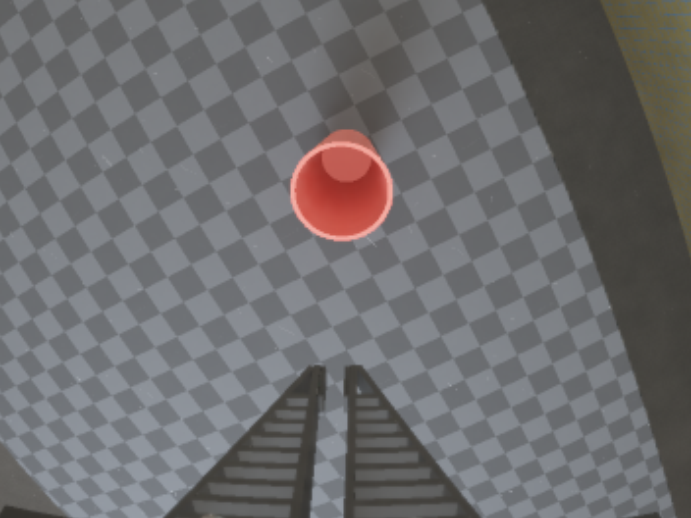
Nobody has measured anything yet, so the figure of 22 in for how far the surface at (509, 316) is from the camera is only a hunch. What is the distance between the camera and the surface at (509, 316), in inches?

21.1

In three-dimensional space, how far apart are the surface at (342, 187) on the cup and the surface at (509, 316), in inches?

8

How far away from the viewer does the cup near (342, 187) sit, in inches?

18.7

